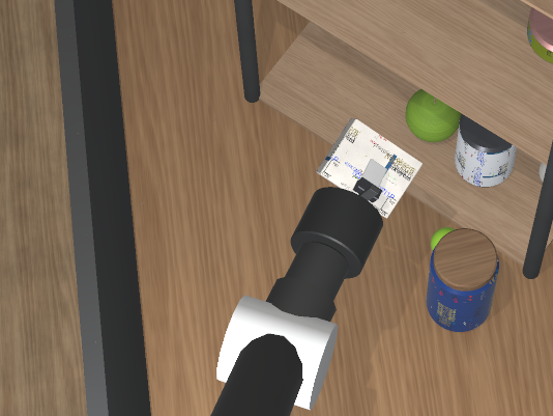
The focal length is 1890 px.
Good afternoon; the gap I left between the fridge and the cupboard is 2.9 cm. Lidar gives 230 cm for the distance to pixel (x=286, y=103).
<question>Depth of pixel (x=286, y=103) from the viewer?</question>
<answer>230 cm</answer>
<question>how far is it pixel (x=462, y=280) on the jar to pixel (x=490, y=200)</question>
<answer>21 cm</answer>
